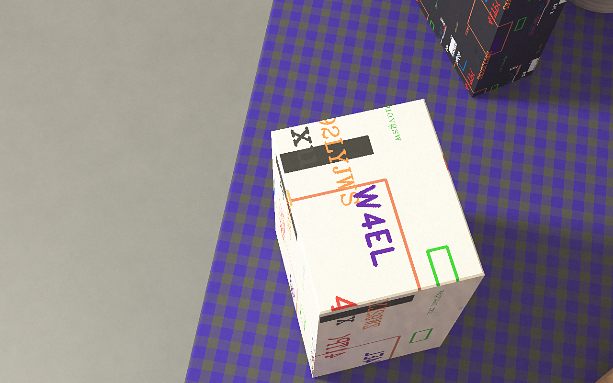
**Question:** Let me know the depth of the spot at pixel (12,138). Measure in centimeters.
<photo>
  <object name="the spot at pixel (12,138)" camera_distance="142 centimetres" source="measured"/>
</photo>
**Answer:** 142

